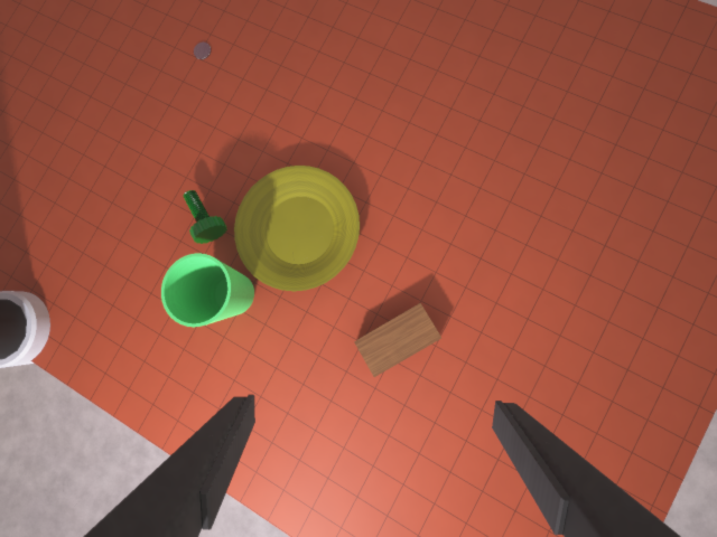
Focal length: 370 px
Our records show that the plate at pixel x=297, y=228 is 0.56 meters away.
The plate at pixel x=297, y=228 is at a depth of 0.56 meters.
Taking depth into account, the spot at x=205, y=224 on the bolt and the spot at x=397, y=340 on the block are 0.32 meters apart.
